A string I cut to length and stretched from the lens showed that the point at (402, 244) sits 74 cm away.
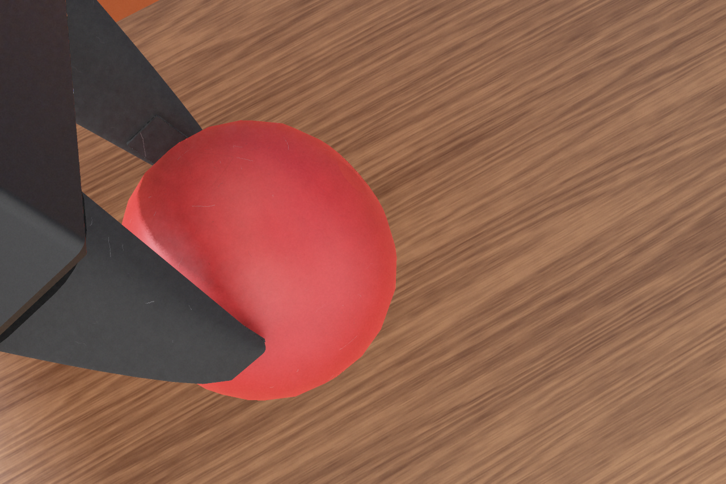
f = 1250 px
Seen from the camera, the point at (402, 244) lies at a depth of 74 cm.
